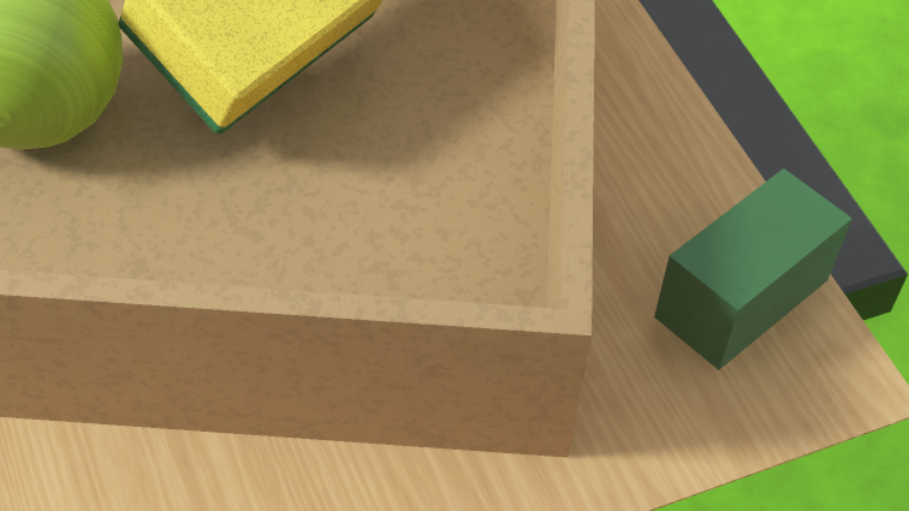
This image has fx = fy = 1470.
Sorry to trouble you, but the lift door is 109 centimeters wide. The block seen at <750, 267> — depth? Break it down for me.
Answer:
Physical span ~ 7.5 cm
Endpoints: (671, 331), (829, 201)
Span in pixels = sqrt((829 - 671)**2 + (331 - 201)**2) = 205 px
Distance = focal length * physical span / span in pixels = 1470 * 7.5 / 205 = 53.8 cm
